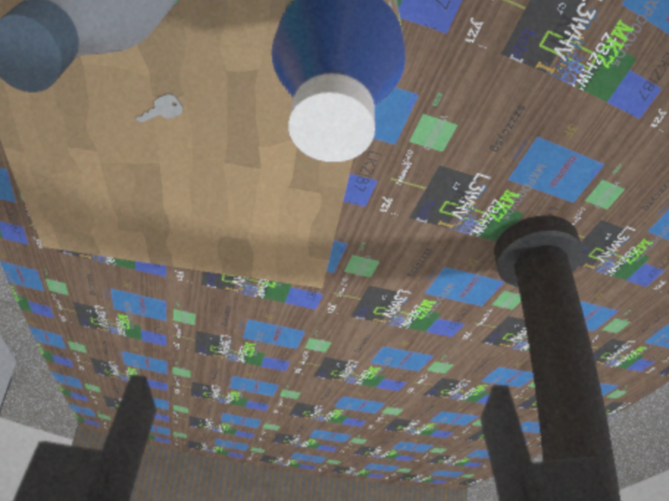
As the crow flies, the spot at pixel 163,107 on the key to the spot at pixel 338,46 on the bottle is 23.7 cm.
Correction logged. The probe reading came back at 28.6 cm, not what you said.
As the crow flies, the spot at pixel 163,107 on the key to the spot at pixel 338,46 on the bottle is 28.6 cm.
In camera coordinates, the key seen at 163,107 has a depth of 44 cm.
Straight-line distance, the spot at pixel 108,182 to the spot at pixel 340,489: 126.3 cm.
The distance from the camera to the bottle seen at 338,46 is 21 cm.
